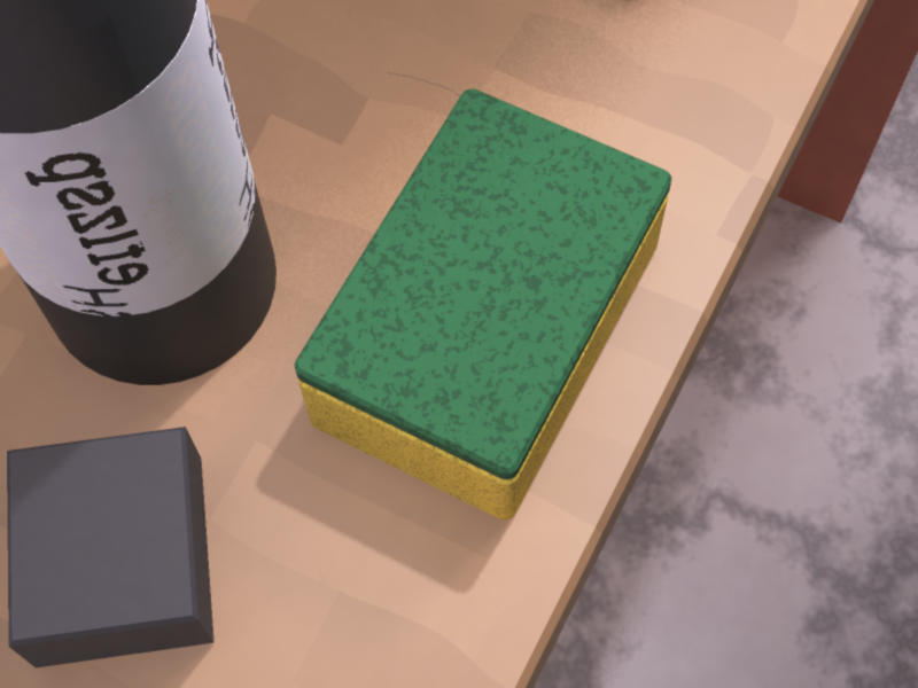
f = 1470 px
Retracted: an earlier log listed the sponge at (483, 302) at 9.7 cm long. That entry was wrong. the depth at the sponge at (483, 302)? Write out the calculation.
Real size ≈ 9.2 cm
Edges: (390, 465), (568, 130)
Size in the image = √((568 - 390)² + (465 - 130)²) = 379 px
Distance from the camera = focal length × real size / size in the image = 1470 × 9.2 / 379 = 35.7 cm
